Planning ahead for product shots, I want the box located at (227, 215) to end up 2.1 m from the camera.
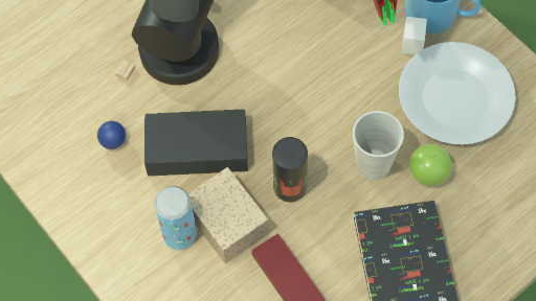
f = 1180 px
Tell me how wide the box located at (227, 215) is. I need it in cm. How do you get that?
Distance ≈ 180.3 cm
Edge pixels: (202, 232), (251, 197)
Size in the image = sqrt((251 - 202)^2 + (232 - 197)^2) = 60 px
Physical size = distance * size in the image / focal length = 180.3 * 60 / 1180 = 9.2 cm
